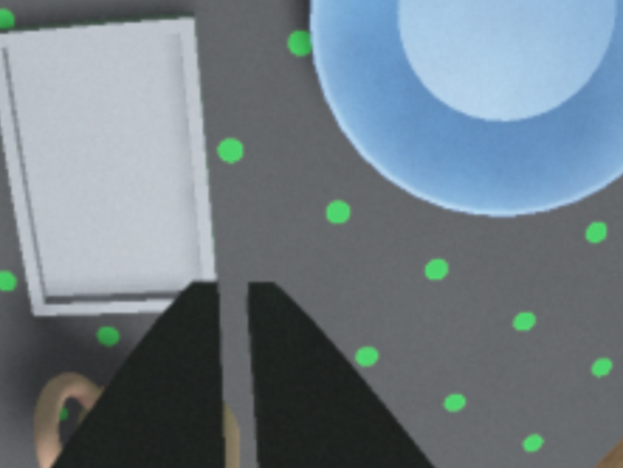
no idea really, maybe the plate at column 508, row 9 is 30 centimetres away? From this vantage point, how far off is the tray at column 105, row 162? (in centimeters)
Around 36.5 centimetres
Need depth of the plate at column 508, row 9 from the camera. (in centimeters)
Around 34.8 centimetres
